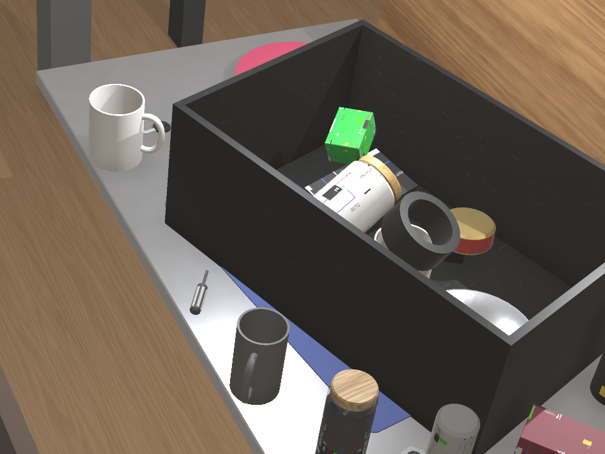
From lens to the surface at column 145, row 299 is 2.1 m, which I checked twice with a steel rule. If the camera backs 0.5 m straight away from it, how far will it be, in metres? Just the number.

2.6

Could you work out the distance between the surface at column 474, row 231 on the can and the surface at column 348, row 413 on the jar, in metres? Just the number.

0.35

